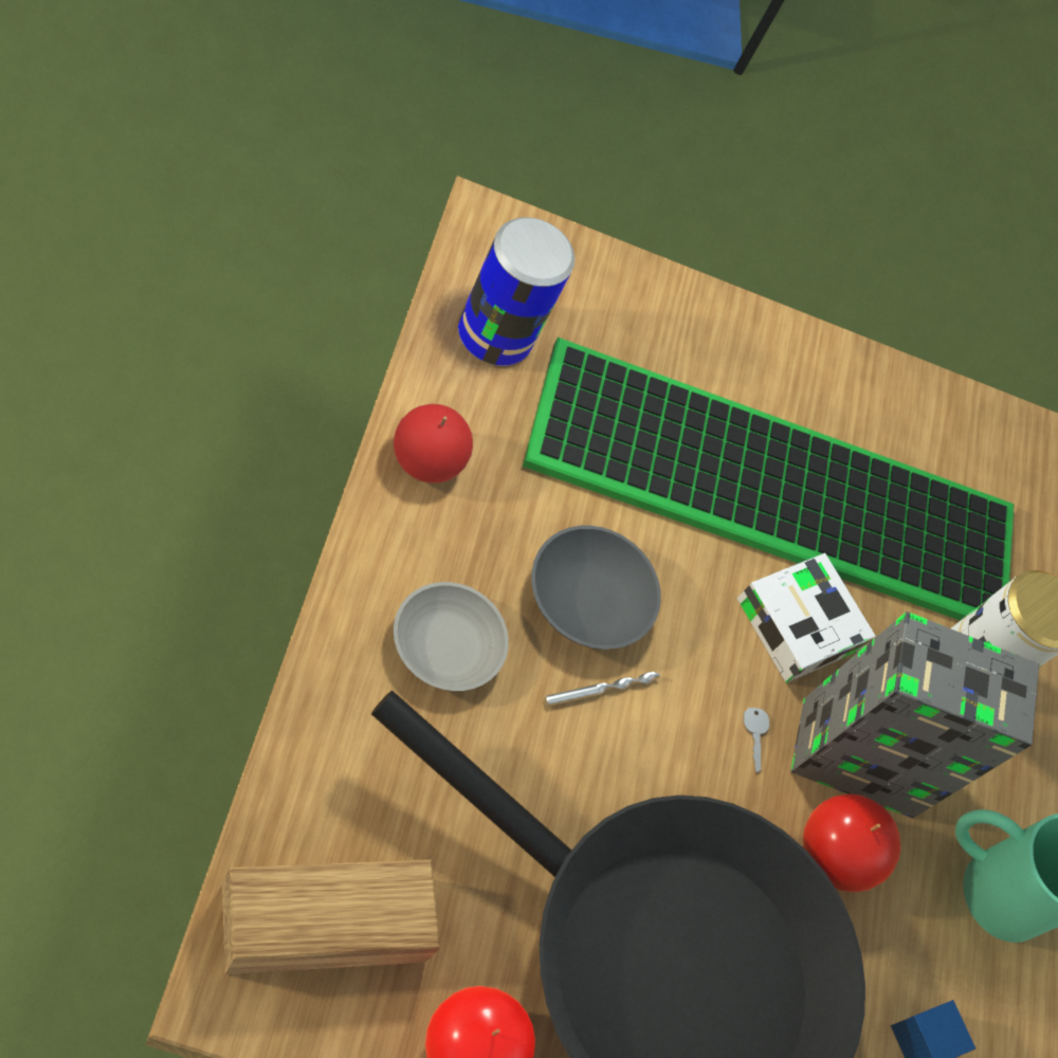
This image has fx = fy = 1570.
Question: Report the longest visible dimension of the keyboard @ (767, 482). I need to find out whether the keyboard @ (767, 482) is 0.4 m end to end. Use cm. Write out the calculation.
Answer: Depth ≈ 132.6 cm
Edge pixels: (539, 401), (1009, 567)
Span in the image = √((1009 − 539)² + (567 − 401)²) = 498 px
Actual span = depth × span in the image ÷ focal length = 132.6 × 498 ÷ 1570 = 42.1 cm
